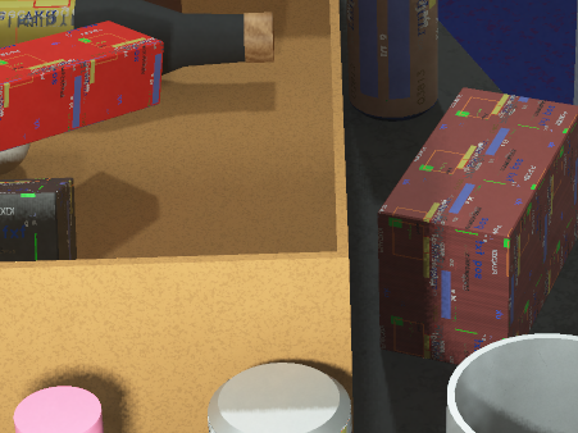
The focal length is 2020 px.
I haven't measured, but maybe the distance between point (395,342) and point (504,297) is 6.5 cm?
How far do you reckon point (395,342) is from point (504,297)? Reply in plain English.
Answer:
A string stretched from point (395,342) to point (504,297) would measure 6.8 cm.
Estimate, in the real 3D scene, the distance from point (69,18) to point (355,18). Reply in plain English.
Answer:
Straight-line distance, point (69,18) to point (355,18): 16.9 cm.
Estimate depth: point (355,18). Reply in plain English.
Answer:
Relative to the camera, point (355,18) sits at a depth of 116.2 cm.
